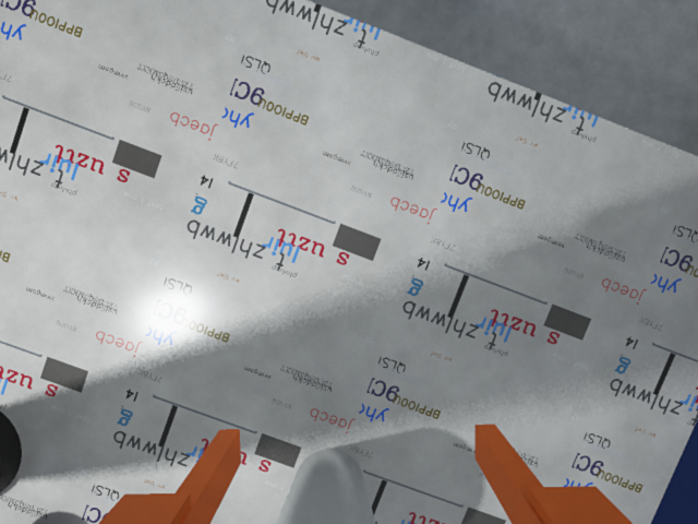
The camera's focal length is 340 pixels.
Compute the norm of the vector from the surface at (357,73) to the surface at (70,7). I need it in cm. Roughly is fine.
23
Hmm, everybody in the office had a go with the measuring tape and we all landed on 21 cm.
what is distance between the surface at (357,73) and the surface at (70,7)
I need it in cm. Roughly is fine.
21
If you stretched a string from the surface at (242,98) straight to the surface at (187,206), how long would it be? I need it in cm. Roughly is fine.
9
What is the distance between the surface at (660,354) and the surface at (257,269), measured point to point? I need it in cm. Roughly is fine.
32
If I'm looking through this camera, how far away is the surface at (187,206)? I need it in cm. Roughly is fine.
25
